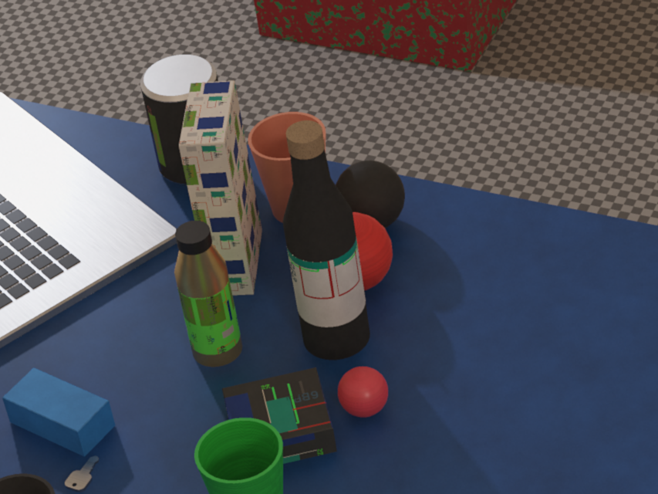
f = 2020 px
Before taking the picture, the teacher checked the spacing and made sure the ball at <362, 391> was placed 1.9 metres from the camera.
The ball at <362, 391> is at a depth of 1.9 metres.
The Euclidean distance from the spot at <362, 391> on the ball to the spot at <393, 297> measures 0.2 metres.
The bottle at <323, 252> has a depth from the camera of 1.9 metres.
